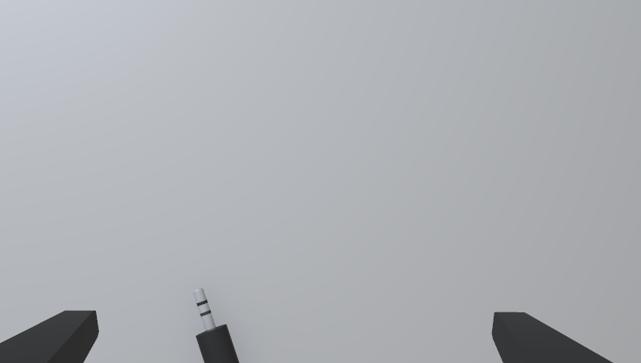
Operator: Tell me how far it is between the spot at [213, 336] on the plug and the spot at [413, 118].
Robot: 10cm
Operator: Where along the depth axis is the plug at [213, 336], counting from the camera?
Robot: 17cm
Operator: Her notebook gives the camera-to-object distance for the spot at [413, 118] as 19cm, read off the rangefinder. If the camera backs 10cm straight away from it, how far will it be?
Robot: 29cm
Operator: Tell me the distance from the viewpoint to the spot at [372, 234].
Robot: 19cm
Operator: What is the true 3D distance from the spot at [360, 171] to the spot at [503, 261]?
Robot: 6cm
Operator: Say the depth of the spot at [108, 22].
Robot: 20cm
